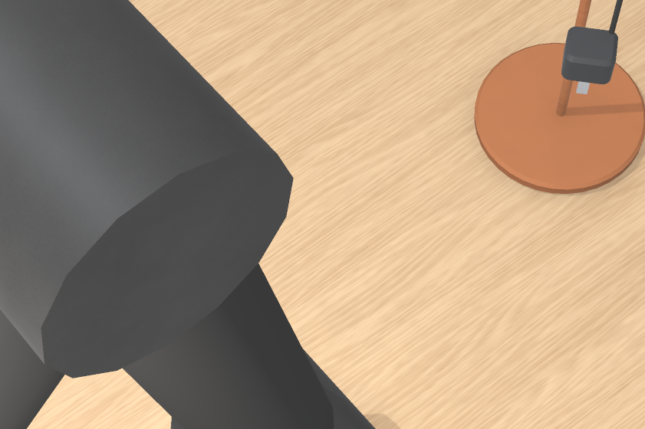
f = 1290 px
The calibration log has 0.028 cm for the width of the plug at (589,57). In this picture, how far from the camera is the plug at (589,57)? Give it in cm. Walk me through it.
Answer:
0.028 cm can't be right, so I'll go by the picture.
True size: about 2.8 cm
Edge pixels: (563, 58), (614, 64)
Size in the image = sqrt((614 - 563)^2 + (64 - 58)^2) = 51 px
Depth = focal length * true size / size in the image = 1290 * 2.8 / 51 = 70.8 cm
